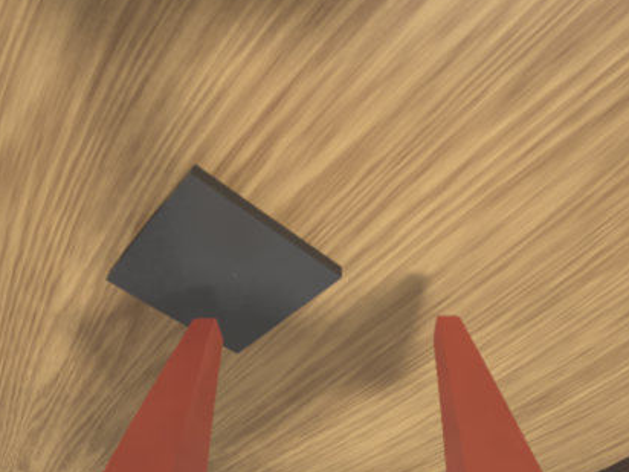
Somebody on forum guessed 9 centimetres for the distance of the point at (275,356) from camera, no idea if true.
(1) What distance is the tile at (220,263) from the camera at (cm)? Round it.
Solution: Roughly 16 centimetres.
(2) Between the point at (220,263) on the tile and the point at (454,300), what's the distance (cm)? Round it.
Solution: Roughly 8 centimetres.
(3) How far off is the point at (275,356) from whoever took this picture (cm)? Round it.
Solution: Roughly 20 centimetres.
